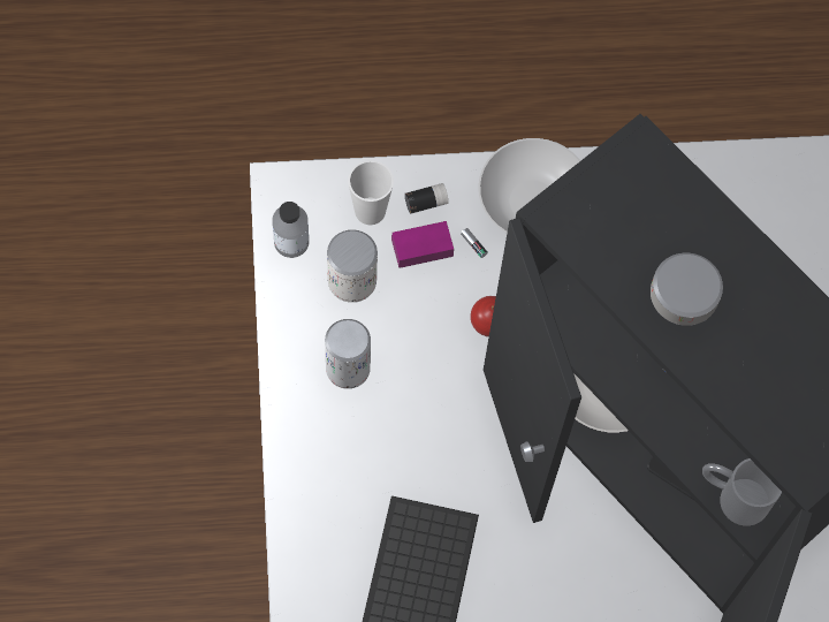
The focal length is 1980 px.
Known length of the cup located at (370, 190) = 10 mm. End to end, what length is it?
Roughly 10 cm. The 10 mm figure must have the wrong number or unit.
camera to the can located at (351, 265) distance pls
289 cm.
